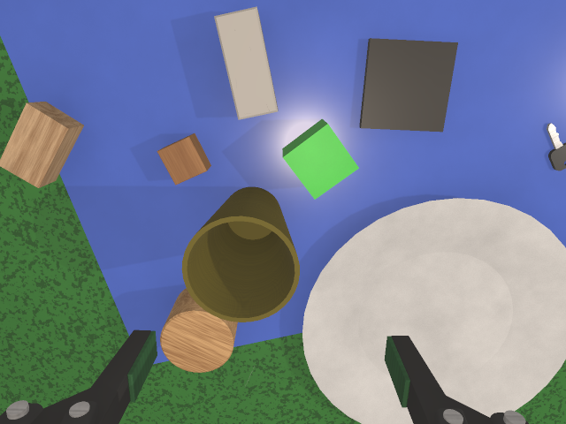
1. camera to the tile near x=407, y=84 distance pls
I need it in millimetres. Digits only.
293
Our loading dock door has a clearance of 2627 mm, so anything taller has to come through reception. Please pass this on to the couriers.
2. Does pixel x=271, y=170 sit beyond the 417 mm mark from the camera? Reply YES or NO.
NO
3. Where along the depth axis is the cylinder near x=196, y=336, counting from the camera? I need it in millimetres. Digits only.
312
